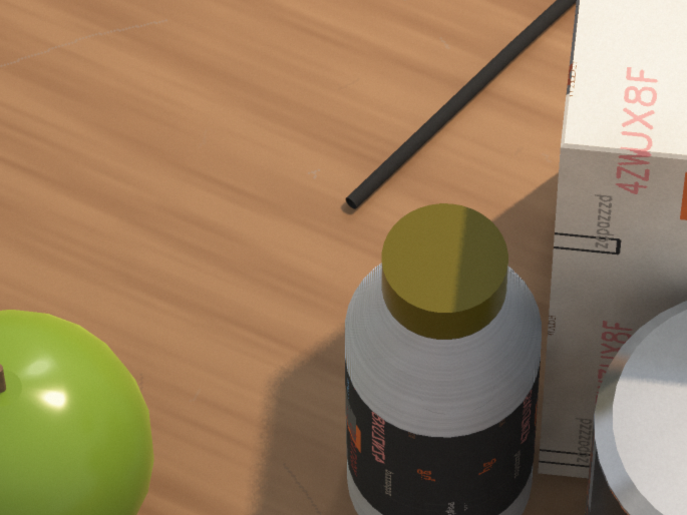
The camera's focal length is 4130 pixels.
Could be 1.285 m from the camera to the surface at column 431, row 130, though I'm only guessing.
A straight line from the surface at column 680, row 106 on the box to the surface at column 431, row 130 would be 0.191 m long.
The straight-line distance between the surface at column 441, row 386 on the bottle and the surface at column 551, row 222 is 0.133 m.
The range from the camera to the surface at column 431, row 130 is 1.121 m.
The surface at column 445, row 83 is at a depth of 1.133 m.
